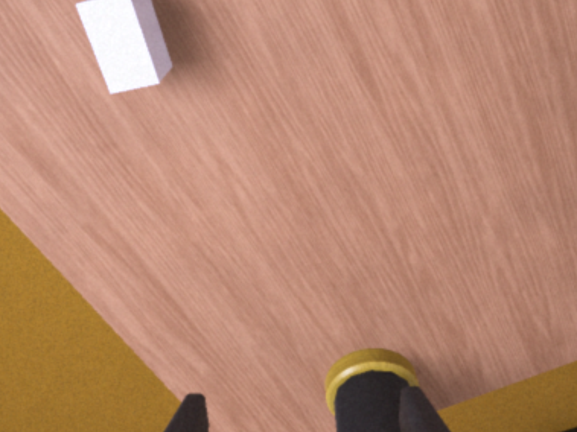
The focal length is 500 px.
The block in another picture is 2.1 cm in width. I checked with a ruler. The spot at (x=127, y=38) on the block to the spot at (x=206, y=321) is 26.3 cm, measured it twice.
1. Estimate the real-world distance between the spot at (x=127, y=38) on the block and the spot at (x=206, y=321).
26.3 cm.
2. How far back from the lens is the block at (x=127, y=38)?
29.6 cm.
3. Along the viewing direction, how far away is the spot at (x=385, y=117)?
36.5 cm.
